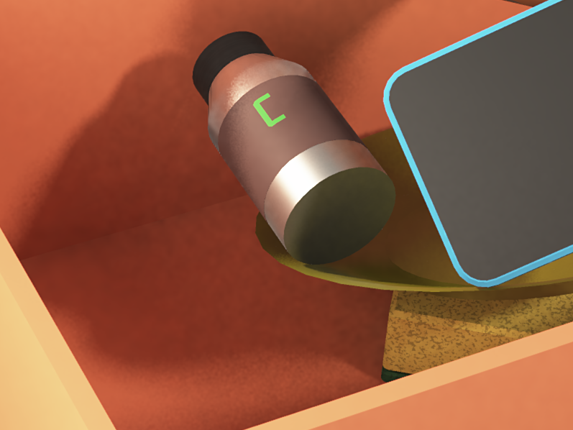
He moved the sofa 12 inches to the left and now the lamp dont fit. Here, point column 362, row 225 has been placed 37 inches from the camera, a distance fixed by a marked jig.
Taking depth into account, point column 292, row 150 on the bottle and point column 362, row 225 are 2 inches apart.
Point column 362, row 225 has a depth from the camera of 37 inches.
